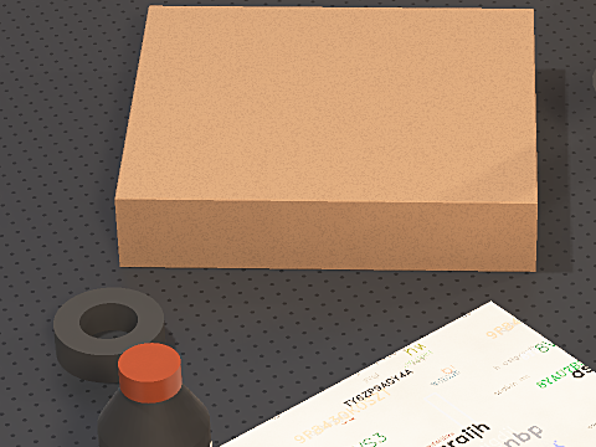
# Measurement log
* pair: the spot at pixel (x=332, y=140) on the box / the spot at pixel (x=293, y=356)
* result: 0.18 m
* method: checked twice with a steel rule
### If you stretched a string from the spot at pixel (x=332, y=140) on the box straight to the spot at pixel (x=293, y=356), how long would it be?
0.18 m

